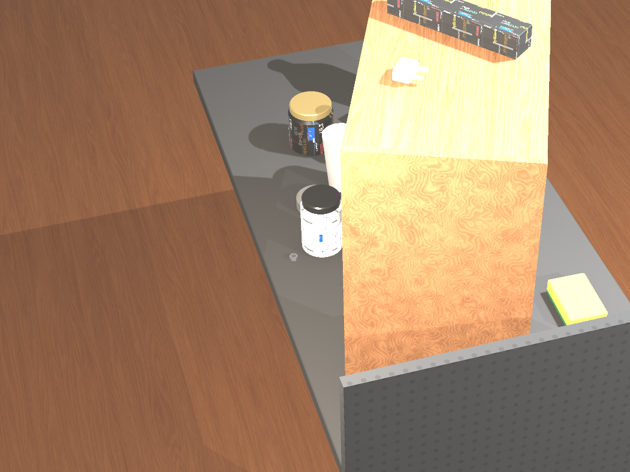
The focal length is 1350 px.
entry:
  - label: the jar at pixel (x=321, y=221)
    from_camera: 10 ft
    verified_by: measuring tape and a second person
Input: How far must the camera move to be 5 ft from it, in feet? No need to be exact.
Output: 5 ft.
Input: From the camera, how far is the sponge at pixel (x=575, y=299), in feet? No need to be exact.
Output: Around 10 ft.
